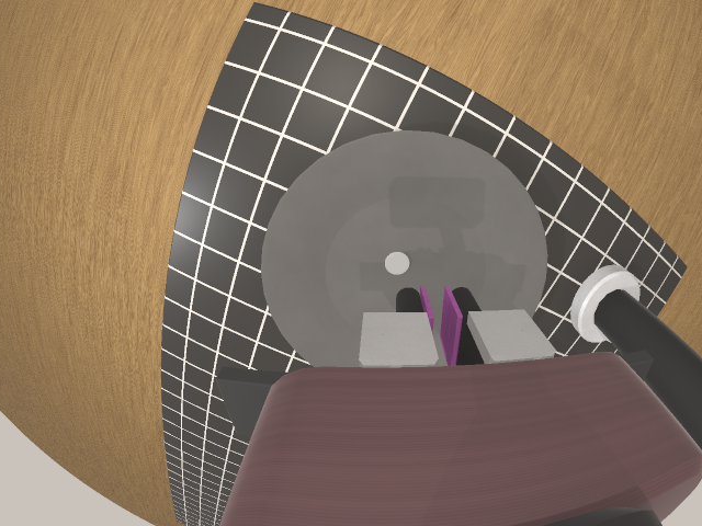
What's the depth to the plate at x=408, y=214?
I'd estimate 259 mm.
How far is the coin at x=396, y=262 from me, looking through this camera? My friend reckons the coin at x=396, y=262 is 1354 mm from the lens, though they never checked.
It's 274 mm away.
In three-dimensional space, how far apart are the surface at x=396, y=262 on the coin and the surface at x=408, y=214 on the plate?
About 43 mm, straight-line.
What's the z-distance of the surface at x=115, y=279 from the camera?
Depth: 1071 mm.
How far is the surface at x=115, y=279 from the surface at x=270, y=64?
About 1250 mm.
